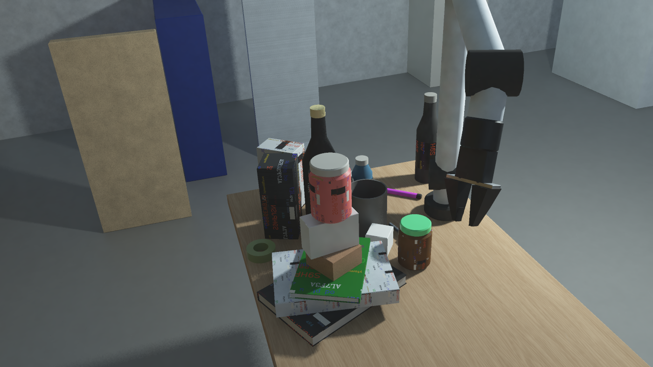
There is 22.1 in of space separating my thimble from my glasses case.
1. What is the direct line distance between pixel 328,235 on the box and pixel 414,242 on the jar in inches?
7.6 in
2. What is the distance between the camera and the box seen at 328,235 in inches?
37.1 in
